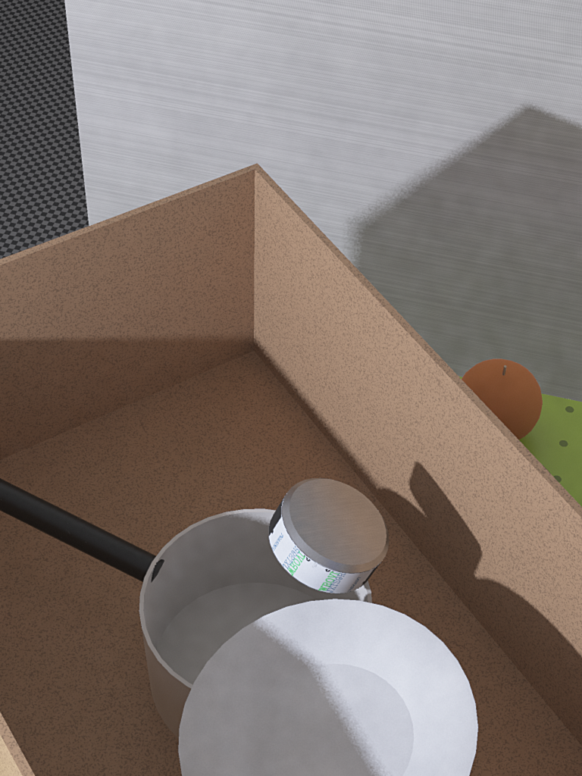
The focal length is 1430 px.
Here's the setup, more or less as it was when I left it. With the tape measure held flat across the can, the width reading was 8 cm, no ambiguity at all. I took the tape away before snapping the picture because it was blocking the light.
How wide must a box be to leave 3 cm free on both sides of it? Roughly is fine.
14 cm

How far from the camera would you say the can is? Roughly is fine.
99 cm

